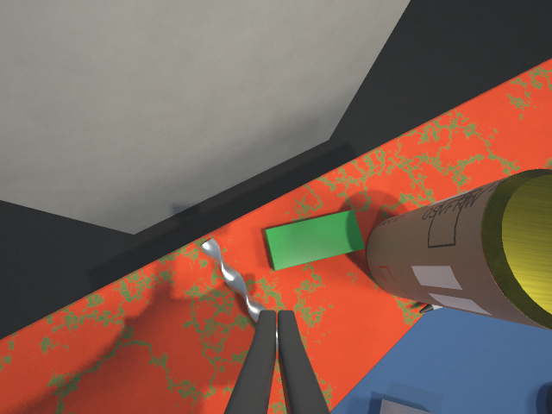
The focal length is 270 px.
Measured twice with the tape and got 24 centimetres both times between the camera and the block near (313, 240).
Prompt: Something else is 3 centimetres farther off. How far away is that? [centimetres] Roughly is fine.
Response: 27 centimetres

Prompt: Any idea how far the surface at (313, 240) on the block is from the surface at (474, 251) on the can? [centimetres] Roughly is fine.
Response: 13 centimetres

